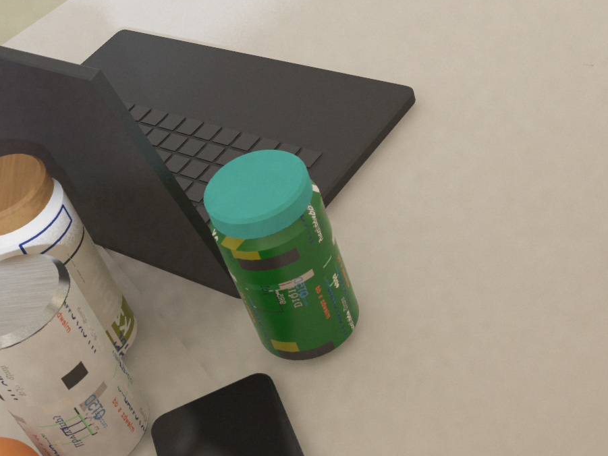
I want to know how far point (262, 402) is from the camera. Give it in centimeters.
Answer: I'd estimate 58.3 centimeters.
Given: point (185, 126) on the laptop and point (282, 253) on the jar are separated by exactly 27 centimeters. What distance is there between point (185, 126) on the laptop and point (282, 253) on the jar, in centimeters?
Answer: Straight line: 27 centimeters.
